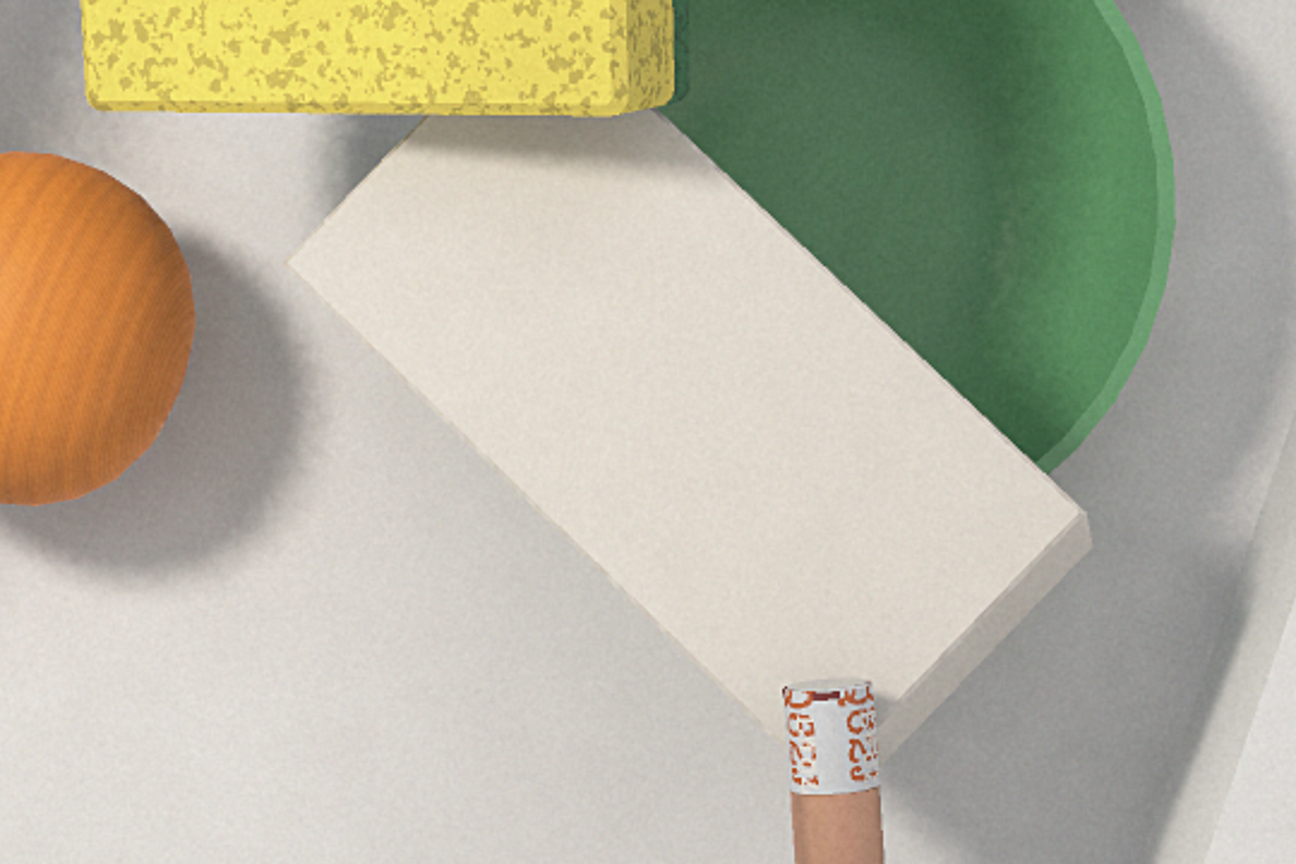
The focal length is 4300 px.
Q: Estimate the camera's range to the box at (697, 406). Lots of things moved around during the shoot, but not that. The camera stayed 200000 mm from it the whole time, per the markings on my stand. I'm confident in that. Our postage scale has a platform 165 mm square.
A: About 701 mm, going by the photo. Is 200000 mm a typo?
